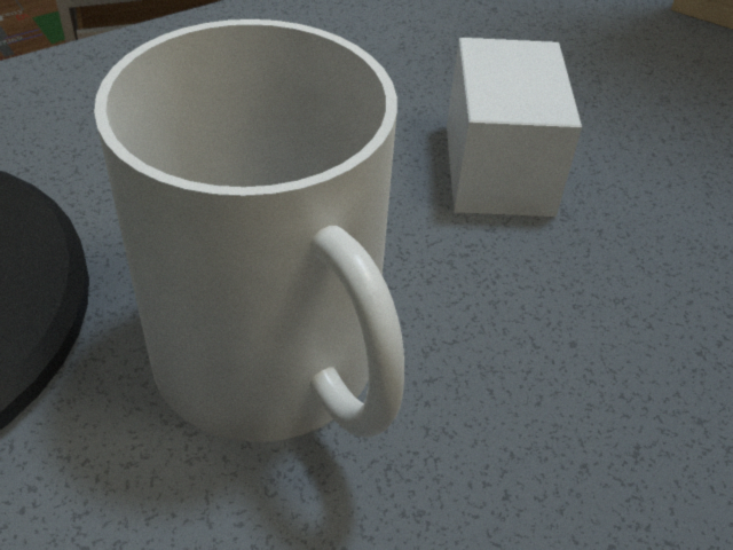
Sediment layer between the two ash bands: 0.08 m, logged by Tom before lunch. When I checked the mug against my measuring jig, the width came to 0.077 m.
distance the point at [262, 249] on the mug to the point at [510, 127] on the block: 0.154 m.
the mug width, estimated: 0.077 m.
